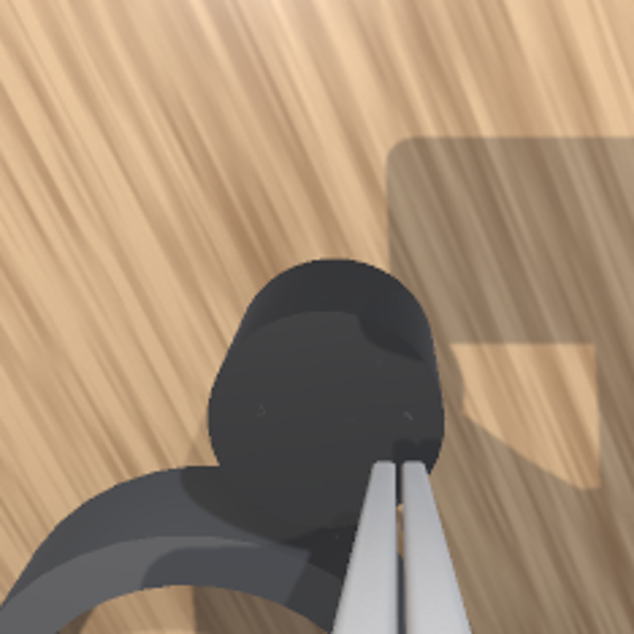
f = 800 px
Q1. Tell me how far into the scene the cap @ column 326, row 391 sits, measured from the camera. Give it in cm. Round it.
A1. About 14 cm.

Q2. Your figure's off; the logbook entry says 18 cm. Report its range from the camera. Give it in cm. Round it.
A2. The answer is 18 cm.

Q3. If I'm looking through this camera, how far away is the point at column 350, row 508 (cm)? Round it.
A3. That's 19 cm.

